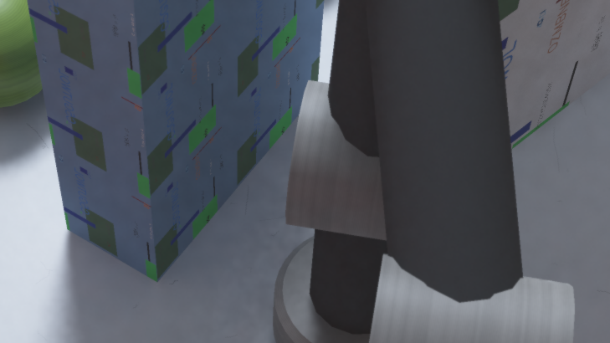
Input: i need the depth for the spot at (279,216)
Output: 28 inches.
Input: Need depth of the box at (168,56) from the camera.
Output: 23 inches.
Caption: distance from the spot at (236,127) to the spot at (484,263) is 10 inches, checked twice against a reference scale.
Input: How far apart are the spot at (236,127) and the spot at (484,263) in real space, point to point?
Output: 10 inches.
